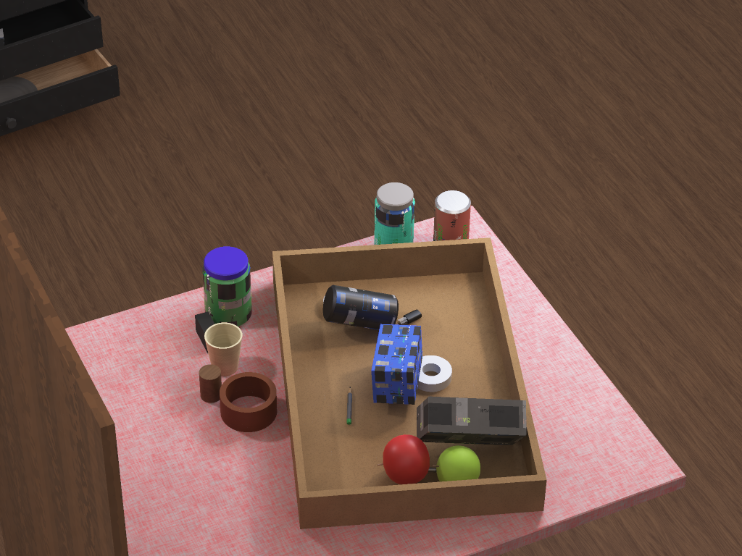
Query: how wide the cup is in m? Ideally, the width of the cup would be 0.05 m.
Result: 0.06 m
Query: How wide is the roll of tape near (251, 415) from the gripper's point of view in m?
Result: 0.1 m
